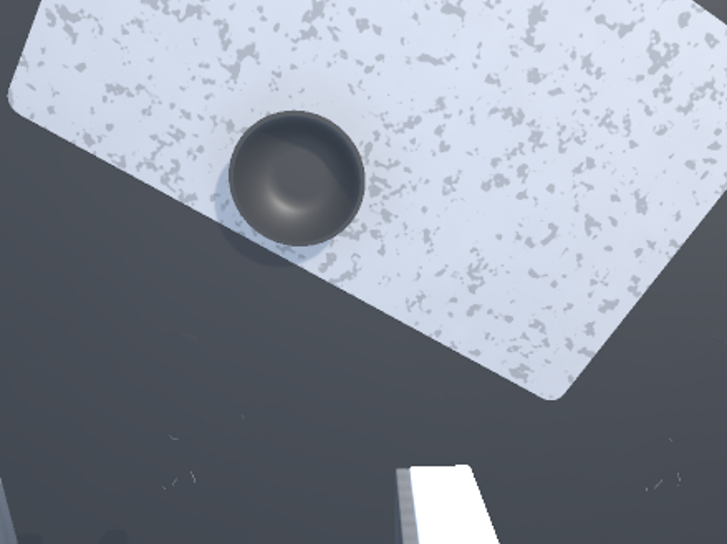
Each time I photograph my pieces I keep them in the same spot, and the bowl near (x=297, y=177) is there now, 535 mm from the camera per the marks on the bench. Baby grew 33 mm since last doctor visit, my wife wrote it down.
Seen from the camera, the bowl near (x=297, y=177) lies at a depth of 535 mm.
